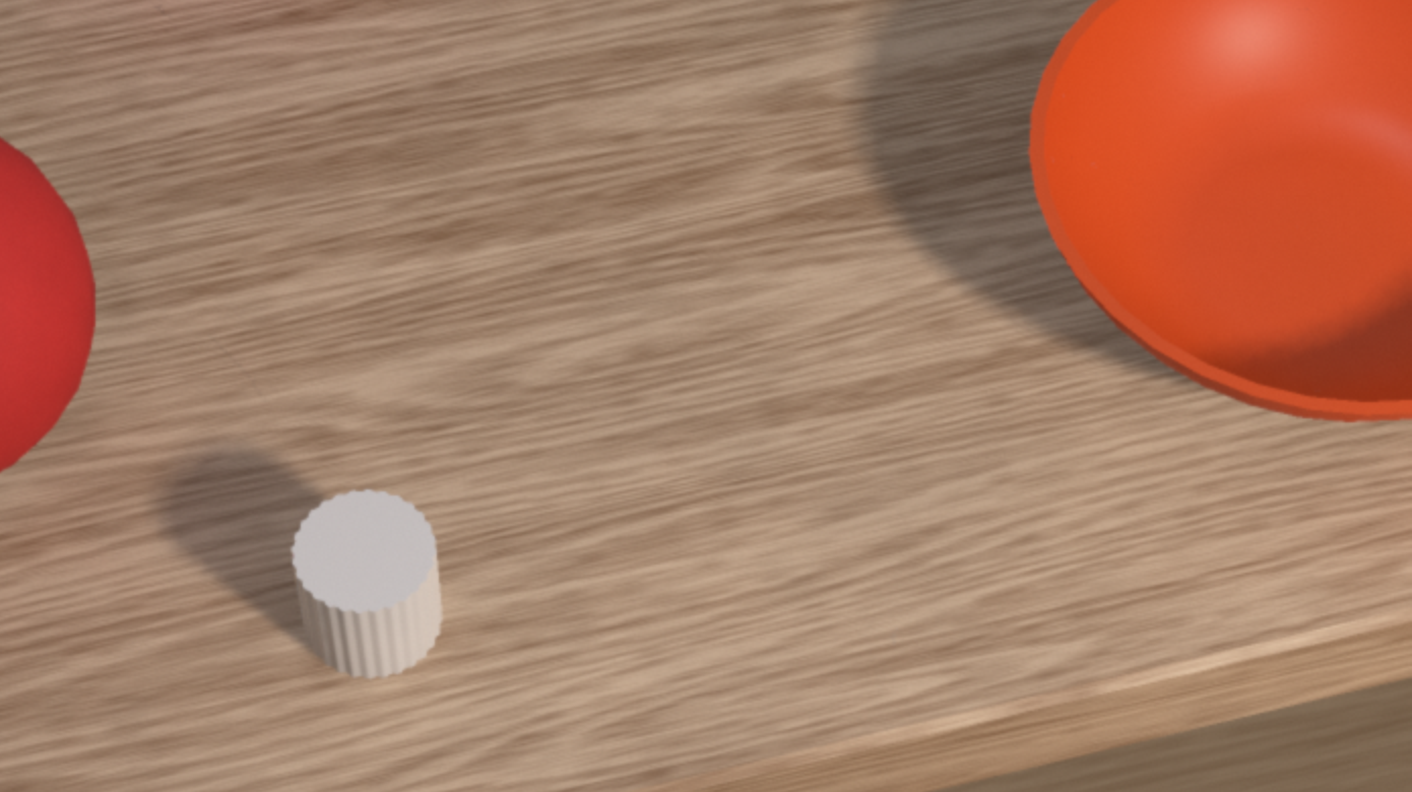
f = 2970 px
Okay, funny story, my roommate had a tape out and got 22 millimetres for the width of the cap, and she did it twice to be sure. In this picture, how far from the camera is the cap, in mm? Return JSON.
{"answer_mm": 468}

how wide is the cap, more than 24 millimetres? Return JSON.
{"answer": false}

